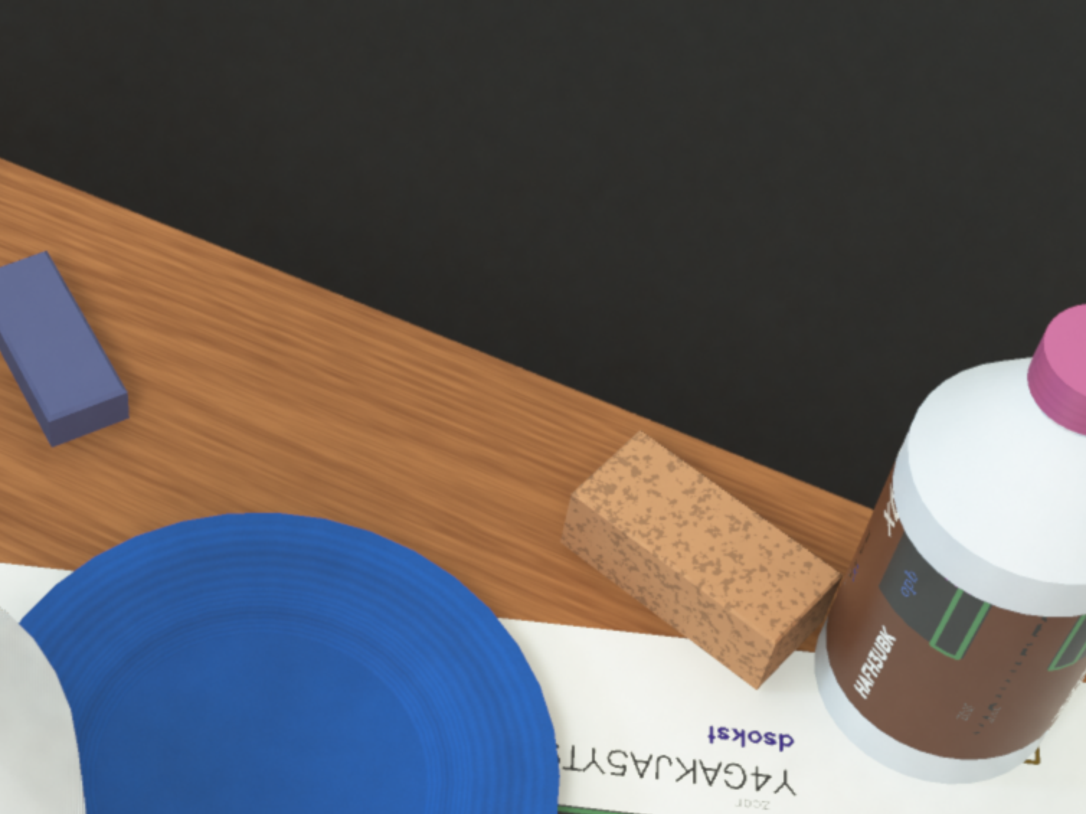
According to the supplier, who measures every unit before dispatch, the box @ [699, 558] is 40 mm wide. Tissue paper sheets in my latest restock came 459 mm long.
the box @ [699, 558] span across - 40 mm
